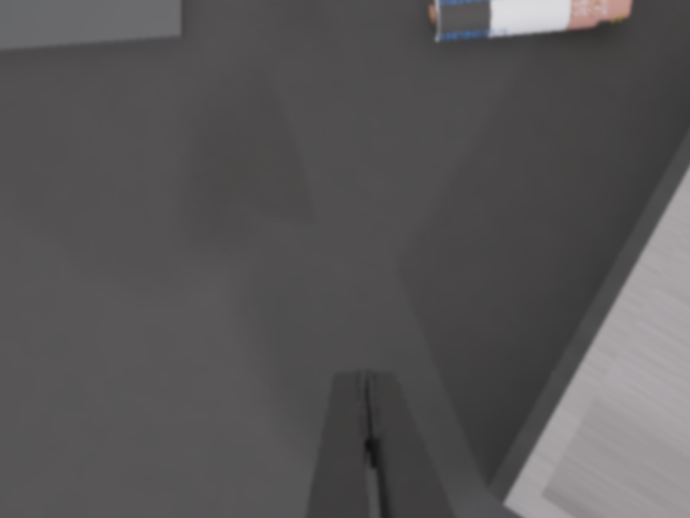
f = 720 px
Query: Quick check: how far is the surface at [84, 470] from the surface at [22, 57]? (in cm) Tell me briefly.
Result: They're about 11.7 centimetres apart.
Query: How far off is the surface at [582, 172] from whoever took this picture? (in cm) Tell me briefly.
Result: Somewhere near 18.9 centimetres.
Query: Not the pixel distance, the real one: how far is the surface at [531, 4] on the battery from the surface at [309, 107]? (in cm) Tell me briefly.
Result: Close to 6.4 centimetres.
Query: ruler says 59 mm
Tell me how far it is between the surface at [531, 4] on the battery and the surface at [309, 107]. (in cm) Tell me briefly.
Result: Based on your figure, 5.9 centimetres.
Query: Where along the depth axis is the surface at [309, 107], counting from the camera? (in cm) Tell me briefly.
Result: Depth: 18.1 centimetres.
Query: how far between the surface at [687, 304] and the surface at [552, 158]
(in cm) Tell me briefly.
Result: 4.5 centimetres
